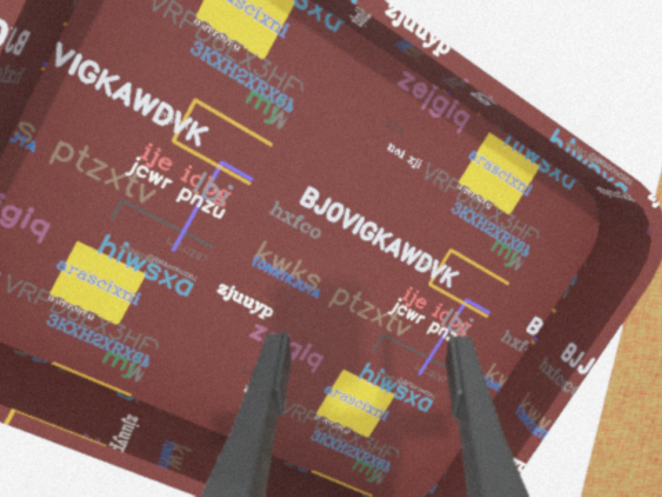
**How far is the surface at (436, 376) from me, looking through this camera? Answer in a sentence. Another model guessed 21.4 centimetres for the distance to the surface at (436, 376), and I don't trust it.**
It's 27 centimetres away.

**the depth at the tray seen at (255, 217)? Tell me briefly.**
Depth: 24.2 centimetres.

